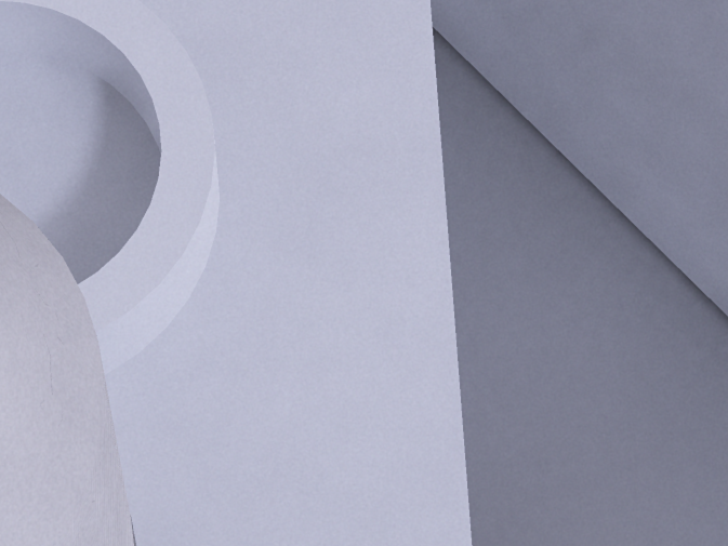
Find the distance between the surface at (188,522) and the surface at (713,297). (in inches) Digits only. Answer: 12
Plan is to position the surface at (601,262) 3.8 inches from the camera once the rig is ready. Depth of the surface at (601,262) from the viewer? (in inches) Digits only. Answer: 42.8
